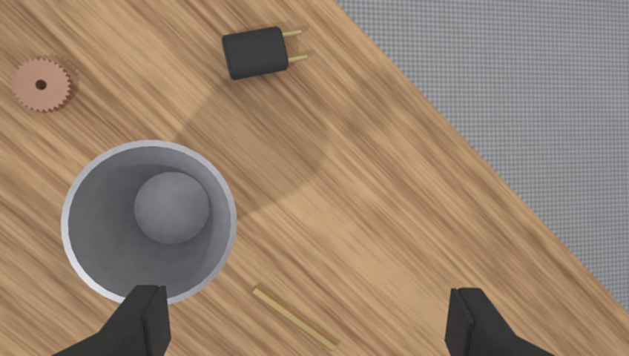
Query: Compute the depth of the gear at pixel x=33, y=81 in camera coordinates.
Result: 0.31 m.
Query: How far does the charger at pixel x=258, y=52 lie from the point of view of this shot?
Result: 0.33 m.
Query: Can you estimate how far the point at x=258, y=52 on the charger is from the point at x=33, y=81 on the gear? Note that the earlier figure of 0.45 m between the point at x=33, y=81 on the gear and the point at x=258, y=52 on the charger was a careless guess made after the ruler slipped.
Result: 0.152 m.
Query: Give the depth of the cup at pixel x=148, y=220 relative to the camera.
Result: 0.331 m.
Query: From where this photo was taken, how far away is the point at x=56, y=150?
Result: 0.321 m.
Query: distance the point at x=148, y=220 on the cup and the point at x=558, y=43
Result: 1.319 m.
